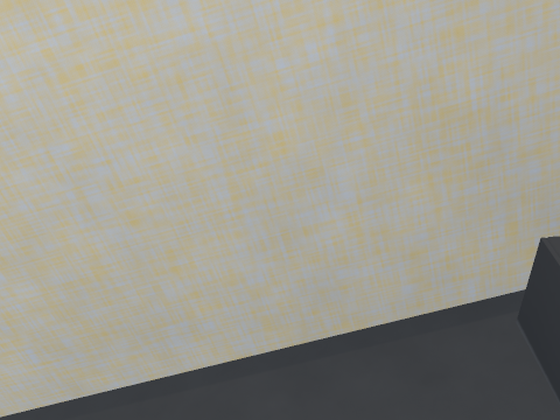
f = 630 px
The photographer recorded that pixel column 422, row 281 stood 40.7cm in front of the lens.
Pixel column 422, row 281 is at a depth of 40.7cm.
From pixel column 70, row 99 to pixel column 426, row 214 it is 21cm.
